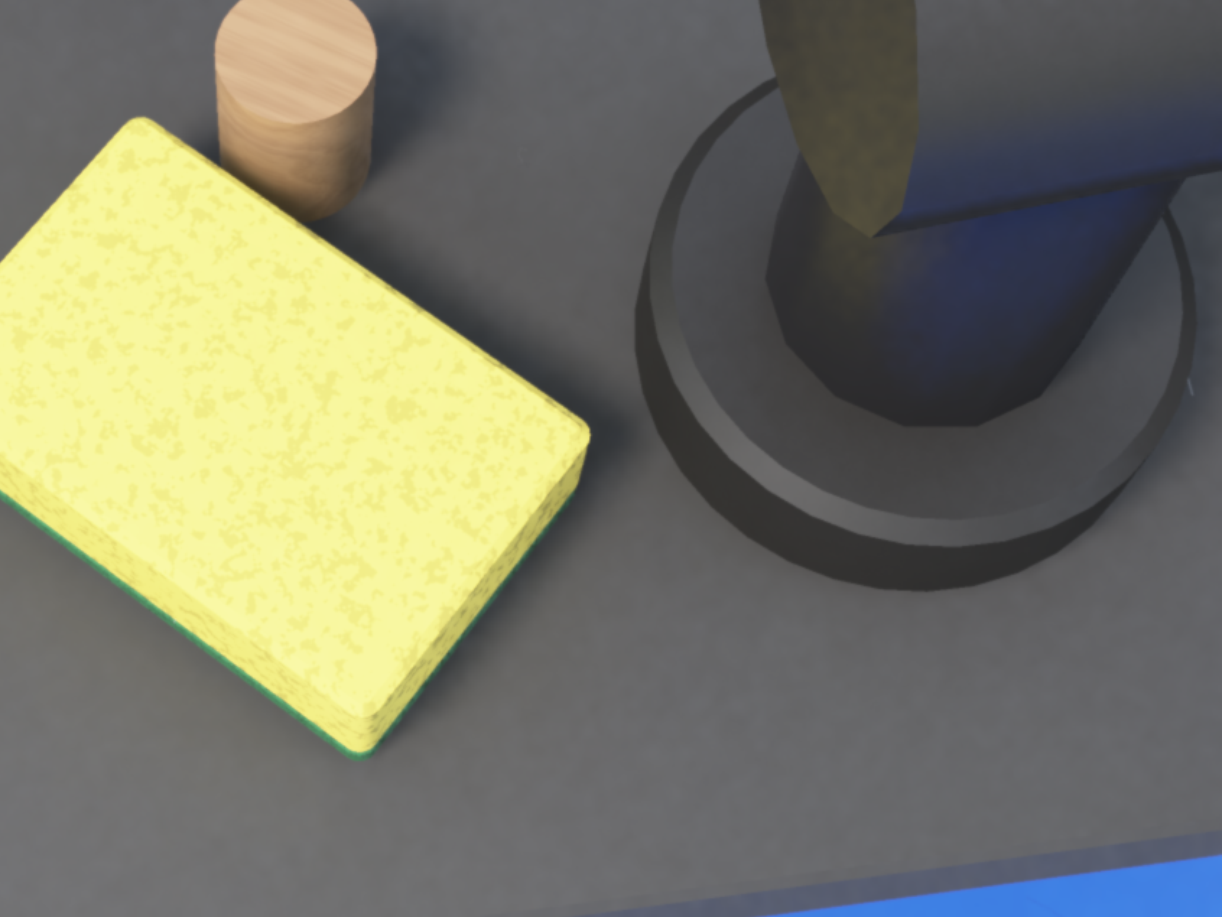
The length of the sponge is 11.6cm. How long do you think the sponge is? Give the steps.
Actual size ≈ 11.6 cm, as given
Answer: 11.6 cm
